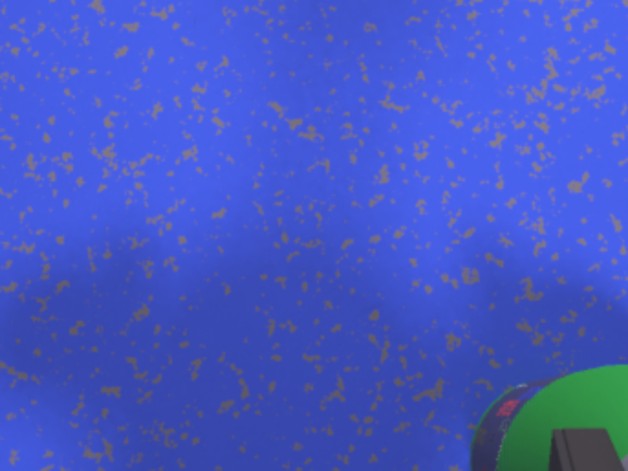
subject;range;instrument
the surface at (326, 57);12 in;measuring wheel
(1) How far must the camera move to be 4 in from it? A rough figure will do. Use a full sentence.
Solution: That comes to 8 in.
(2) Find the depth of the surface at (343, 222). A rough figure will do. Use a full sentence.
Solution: Measured from the camera, the surface at (343, 222) is 12 in away.
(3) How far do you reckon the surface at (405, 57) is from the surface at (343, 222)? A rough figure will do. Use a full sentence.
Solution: A string stretched from the surface at (405, 57) to the surface at (343, 222) would measure 2 in.
